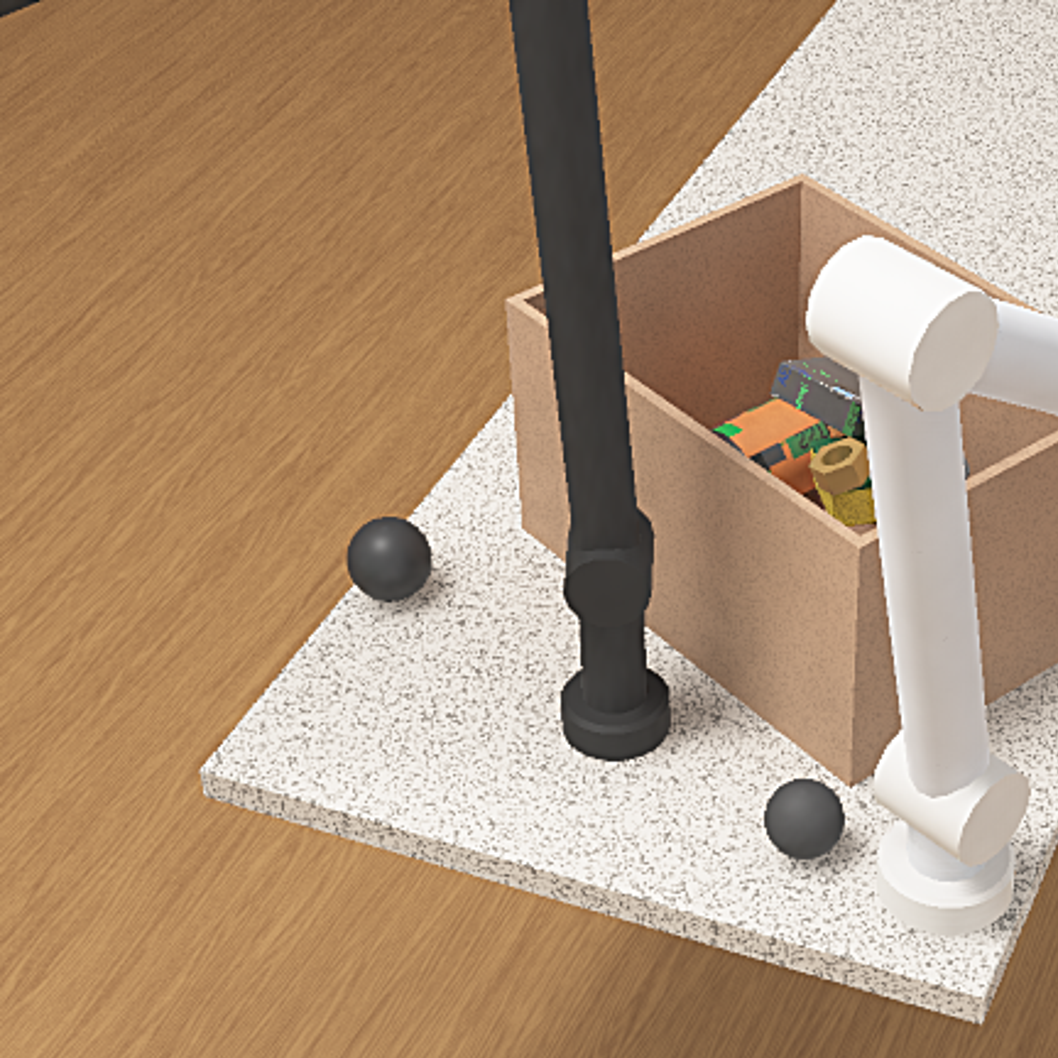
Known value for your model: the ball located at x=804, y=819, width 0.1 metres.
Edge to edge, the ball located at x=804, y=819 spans 0.1 metres.
